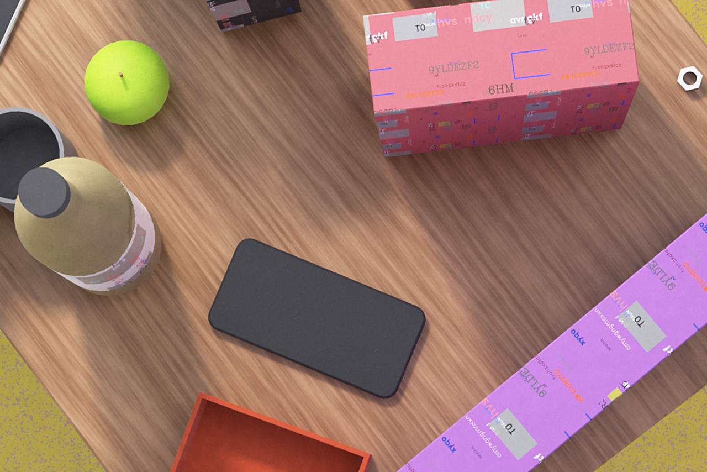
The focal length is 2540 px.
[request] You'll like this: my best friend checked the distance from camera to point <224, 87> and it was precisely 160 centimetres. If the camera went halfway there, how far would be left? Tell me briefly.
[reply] Going by the figure you gave, it's 80 centimetres.
